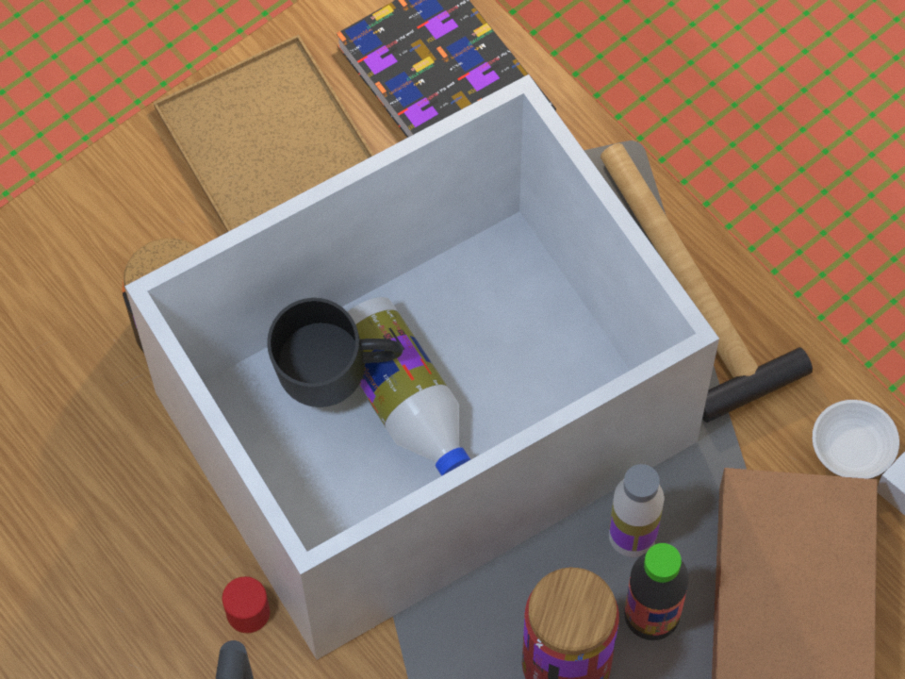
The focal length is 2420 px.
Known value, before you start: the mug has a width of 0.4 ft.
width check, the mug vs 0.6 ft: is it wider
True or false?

false

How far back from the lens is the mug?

9.2 ft

